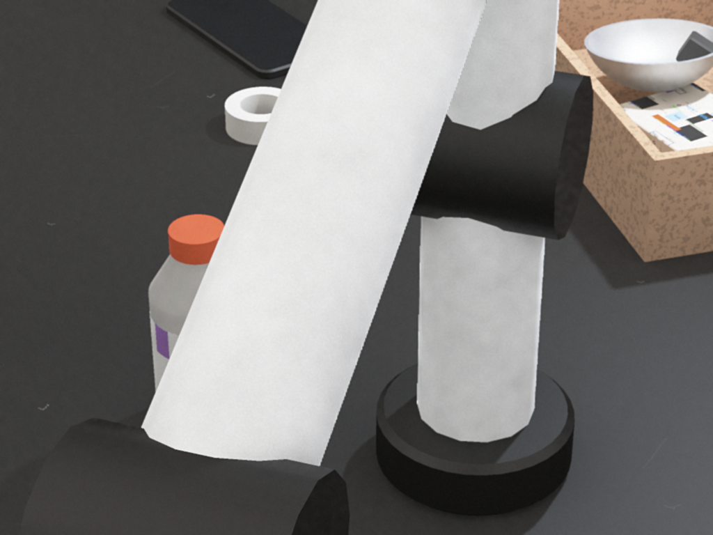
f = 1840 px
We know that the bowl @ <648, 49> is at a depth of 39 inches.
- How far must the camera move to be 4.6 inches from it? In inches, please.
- 34.4 inches
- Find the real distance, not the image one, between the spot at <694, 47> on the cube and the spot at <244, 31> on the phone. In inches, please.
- 10.2 inches
